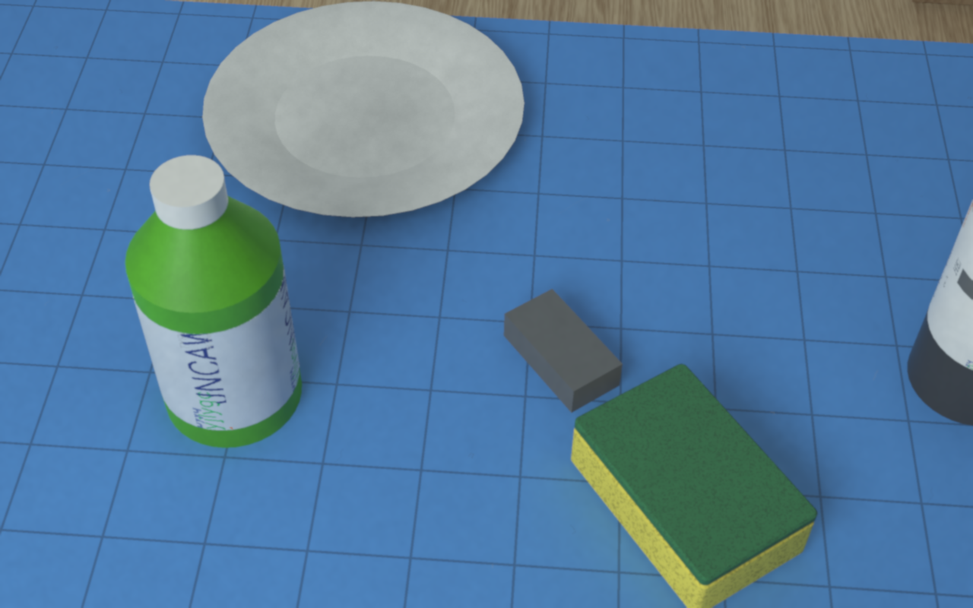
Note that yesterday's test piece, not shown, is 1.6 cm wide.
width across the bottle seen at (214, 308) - 6.5 cm
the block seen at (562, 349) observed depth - 66.1 cm
